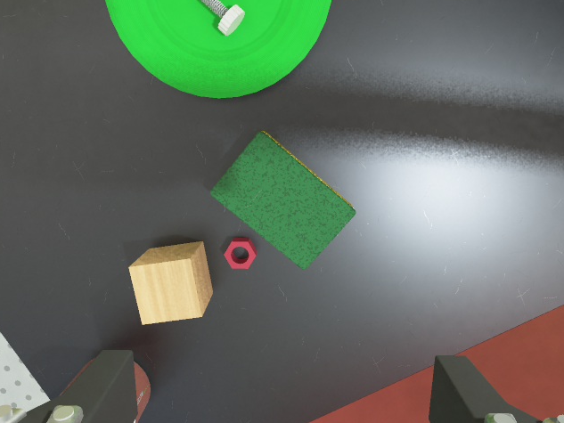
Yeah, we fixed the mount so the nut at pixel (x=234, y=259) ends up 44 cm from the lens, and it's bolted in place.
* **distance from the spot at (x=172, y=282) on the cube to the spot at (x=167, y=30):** 23 cm
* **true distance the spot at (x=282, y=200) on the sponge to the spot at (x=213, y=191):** 7 cm
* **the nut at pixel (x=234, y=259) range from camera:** 44 cm
